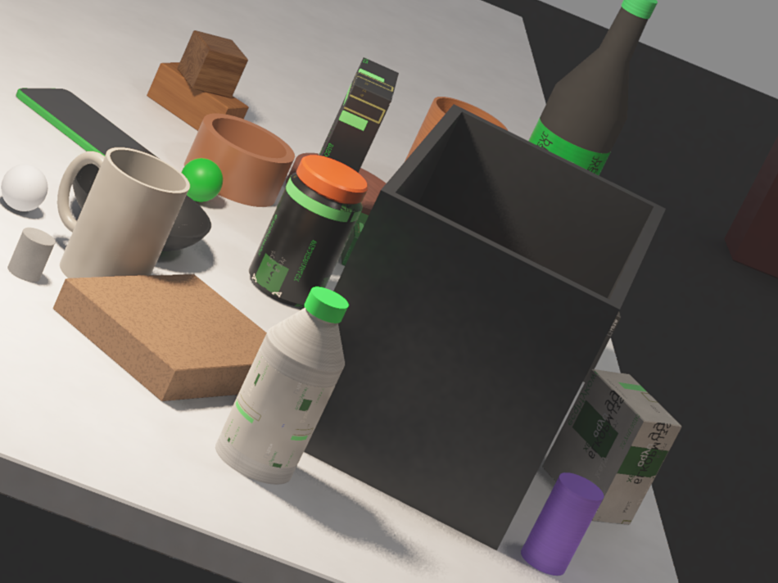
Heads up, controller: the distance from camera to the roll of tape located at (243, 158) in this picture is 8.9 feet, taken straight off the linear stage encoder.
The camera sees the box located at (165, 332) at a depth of 7.6 feet.
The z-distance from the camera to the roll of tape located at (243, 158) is 8.9 feet.
